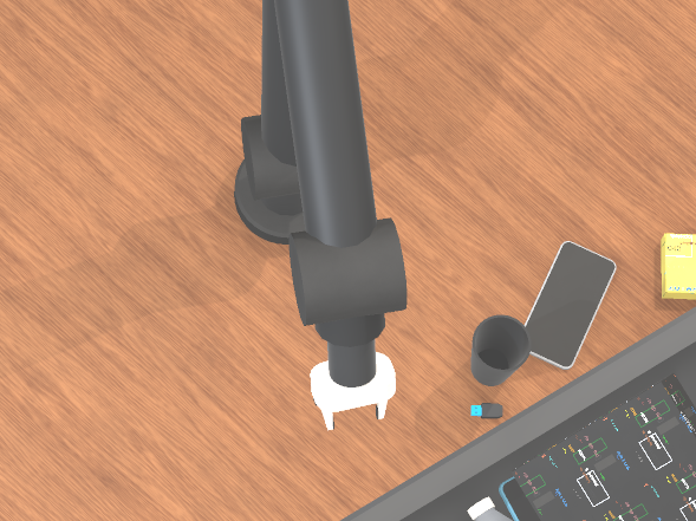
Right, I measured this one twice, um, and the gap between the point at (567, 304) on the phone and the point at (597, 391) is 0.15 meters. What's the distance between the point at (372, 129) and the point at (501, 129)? 0.17 meters.
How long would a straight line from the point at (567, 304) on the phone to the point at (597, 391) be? 0.15 meters.
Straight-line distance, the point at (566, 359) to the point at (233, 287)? 0.42 meters.
